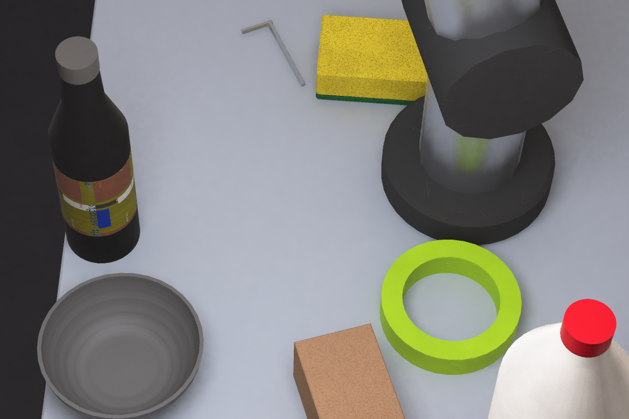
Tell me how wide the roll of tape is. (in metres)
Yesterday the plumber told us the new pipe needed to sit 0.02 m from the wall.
It's about 0.11 m across.
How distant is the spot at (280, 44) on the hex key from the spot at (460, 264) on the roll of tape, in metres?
I get 0.27 m.
